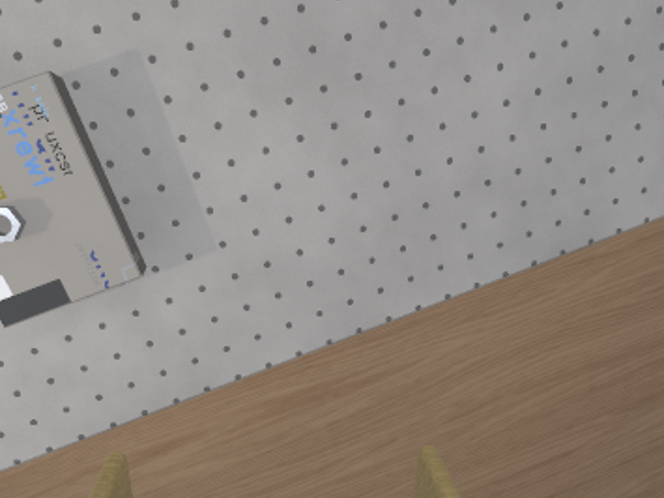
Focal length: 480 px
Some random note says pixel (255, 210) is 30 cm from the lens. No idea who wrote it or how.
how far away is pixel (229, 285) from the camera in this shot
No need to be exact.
23 cm
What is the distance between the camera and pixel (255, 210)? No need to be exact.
22 cm
